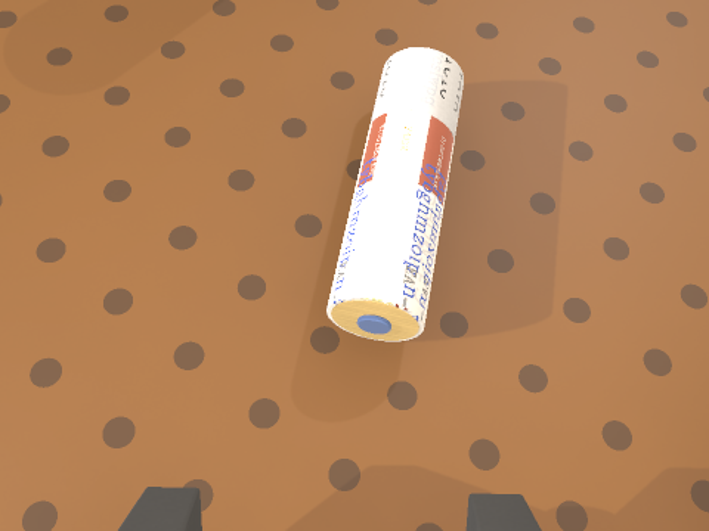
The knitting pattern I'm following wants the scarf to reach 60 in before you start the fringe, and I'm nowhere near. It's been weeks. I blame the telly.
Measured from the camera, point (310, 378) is 6.1 in away.
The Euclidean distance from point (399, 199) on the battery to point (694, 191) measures 3.4 in.
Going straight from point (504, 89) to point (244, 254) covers 3.4 in.
